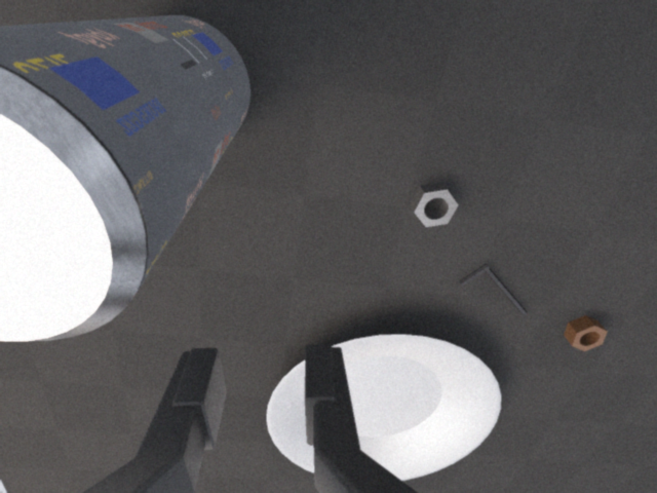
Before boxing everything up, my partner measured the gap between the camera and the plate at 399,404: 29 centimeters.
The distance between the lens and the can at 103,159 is 5.9 centimeters.
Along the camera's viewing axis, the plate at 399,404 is 29 centimeters out.
